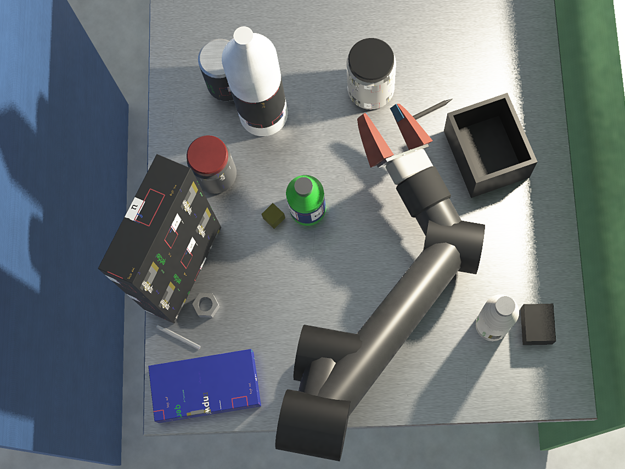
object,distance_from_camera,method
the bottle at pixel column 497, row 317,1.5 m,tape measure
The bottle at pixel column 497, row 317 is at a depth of 1.5 m.
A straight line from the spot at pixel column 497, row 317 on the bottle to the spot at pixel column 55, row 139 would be 1 m long.
